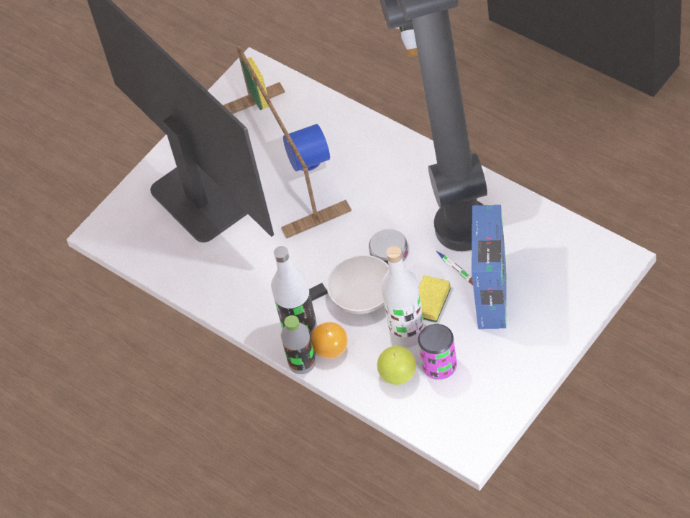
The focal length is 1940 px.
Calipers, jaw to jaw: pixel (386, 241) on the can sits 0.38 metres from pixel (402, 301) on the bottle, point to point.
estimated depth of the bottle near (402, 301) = 5.12 metres
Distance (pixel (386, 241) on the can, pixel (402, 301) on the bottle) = 0.38 metres
